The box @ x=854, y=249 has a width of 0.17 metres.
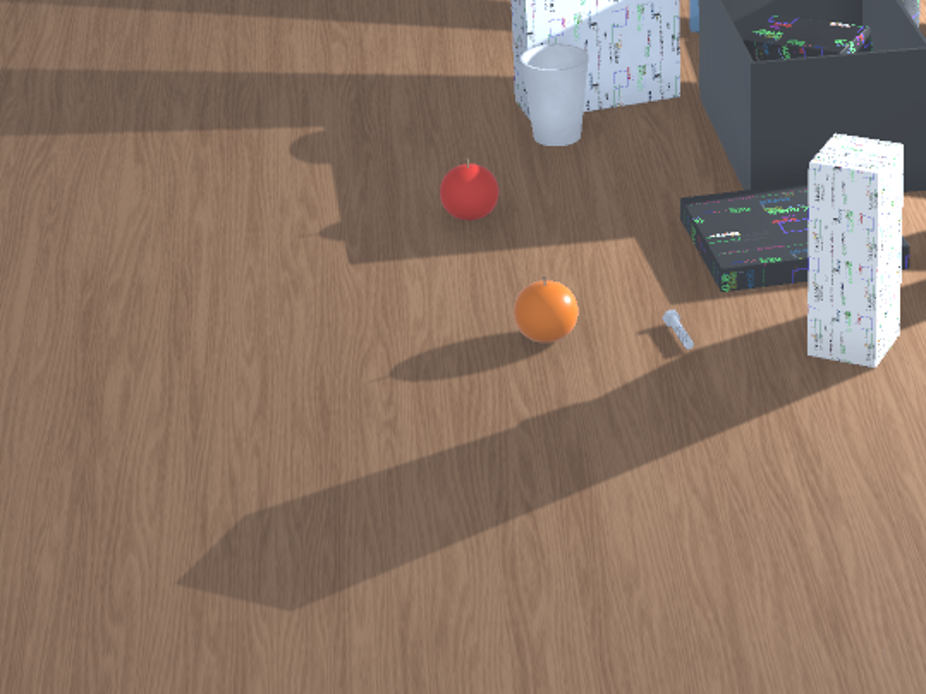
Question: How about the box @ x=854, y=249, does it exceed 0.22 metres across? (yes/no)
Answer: No

